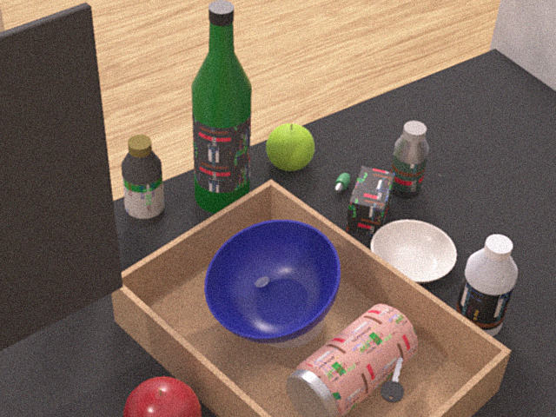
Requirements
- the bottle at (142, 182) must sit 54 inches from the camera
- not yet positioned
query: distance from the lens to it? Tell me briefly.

Roughly 47.6 inches.

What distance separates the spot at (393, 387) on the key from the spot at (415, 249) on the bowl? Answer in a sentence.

I'd say 10.3 inches.

